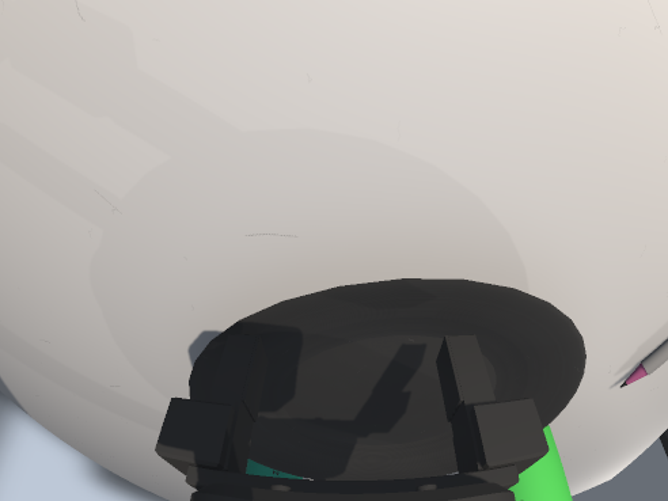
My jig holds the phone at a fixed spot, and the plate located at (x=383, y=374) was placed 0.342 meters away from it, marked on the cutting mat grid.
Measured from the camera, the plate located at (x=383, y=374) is 0.342 meters away.
